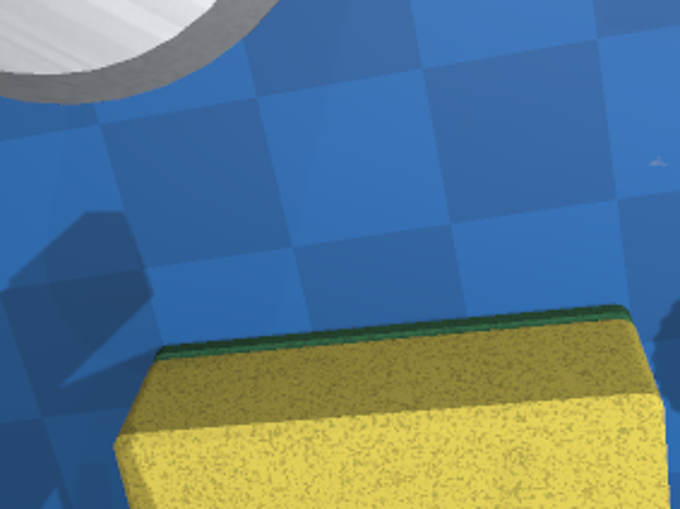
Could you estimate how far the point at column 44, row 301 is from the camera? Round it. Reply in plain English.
About 26 cm.
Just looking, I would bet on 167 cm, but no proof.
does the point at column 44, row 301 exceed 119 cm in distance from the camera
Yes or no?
no
